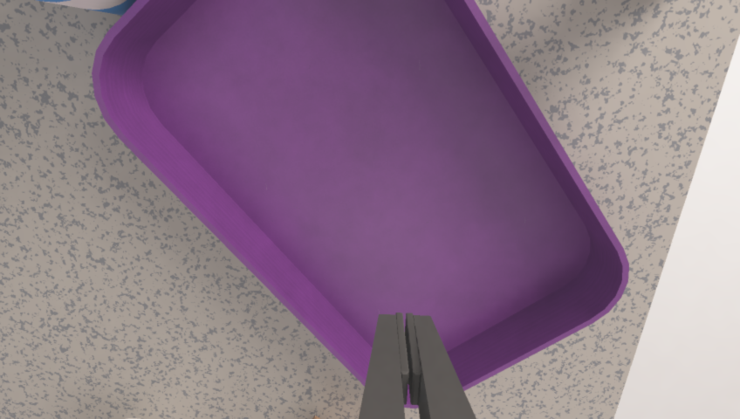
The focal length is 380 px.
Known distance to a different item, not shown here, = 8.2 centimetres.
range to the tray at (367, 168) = 25.5 centimetres
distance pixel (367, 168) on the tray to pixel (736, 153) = 115.8 centimetres
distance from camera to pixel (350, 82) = 23.6 centimetres
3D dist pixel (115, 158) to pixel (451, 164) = 22.7 centimetres
